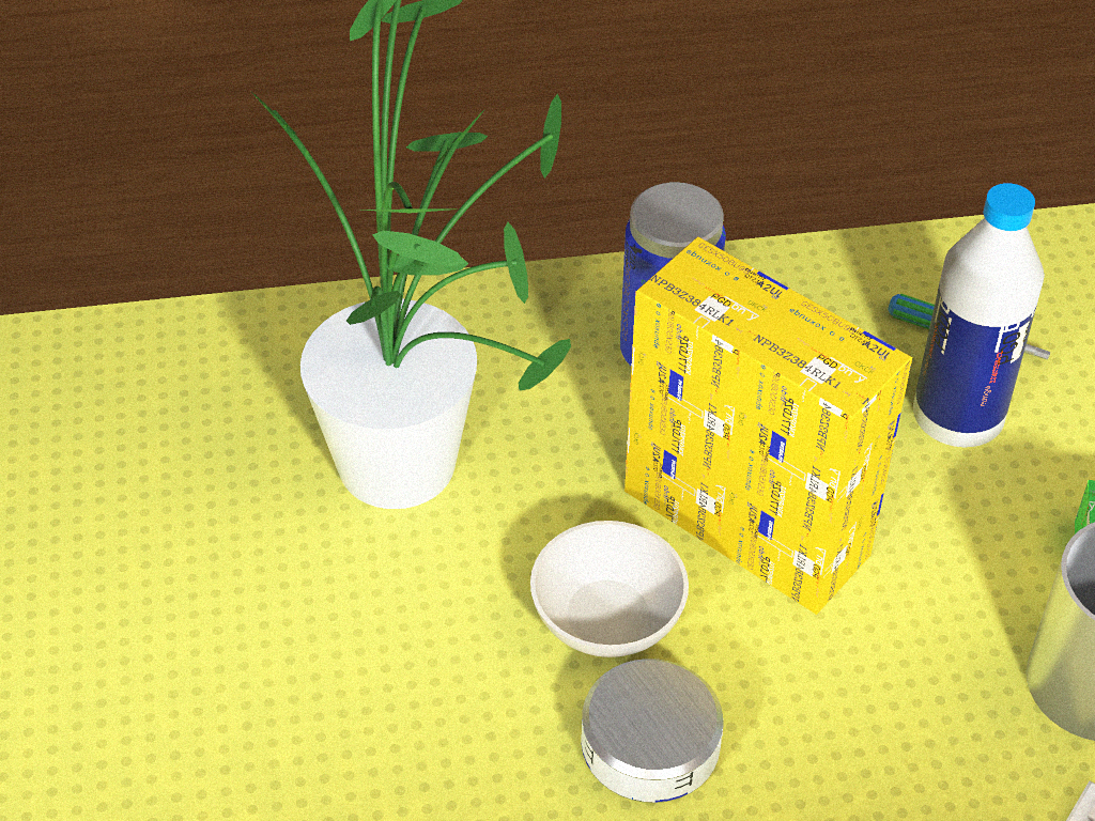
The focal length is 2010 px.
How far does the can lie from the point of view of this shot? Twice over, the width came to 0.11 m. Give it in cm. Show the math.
Real size = 11.0 cm (from the question)
Endpoints: (582, 728), (721, 733)
Apparent size = sqrt((721 - 582)^2 + (733 - 728)^2) = 139 px
Distance = focal length * real size / apparent size = 2010 * 11.0 / 139 = 159.1 cm
